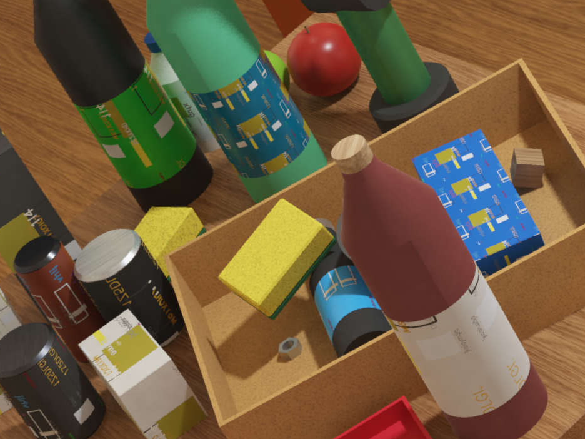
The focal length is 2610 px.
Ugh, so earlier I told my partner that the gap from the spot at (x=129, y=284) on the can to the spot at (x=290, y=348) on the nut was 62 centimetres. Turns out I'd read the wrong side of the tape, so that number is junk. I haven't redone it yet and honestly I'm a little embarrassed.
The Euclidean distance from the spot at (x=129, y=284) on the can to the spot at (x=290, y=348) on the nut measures 18 centimetres.
